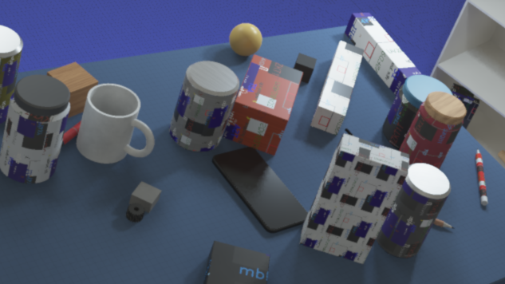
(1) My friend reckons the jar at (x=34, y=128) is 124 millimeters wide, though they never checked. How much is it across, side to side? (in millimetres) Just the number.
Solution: 68
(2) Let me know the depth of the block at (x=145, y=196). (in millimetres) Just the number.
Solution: 1254
